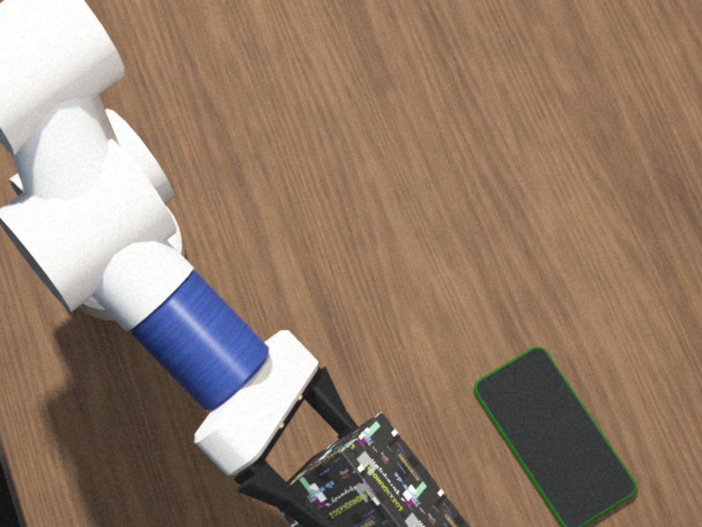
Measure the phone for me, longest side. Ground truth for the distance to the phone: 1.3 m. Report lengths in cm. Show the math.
Distance ≈ 130.0 cm (your figure)
Edges: (506, 364), (604, 514)
Span in pixels = √((604 - 506)² + (514 - 364)²) = 179 px
Focal length ≈ 1600 px
Physical span = distance × span in pixels / focal length = 130.0 × 179 / 1600 = 14.5 cm
